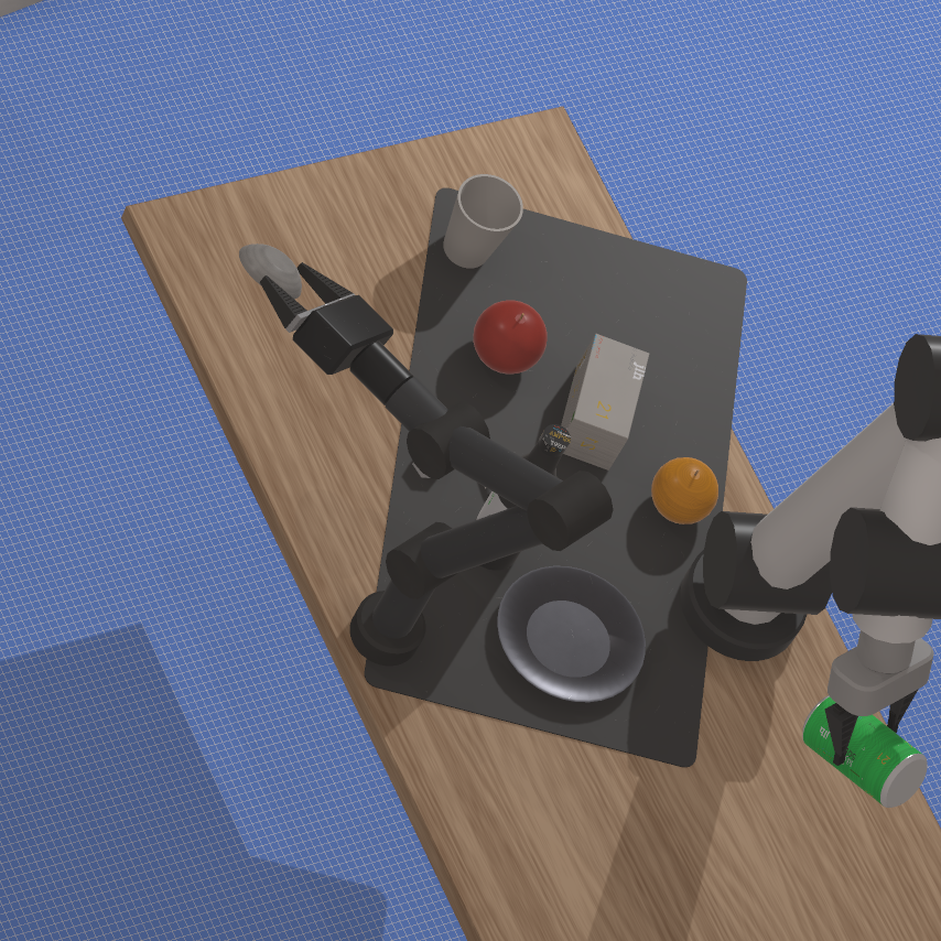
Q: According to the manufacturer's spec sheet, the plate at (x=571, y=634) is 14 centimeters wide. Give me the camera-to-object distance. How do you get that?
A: Physical size = 14.0 cm (from the question)
Opposite edges: (516, 579), (625, 688)
Apparent size = √((625 - 516)² + (688 - 579)²) = 154 px
Focal length ≈ 5270 px
Distance = focal length · physical size / apparent size = 5270 · 14.0 / 154 = 479.1 cm
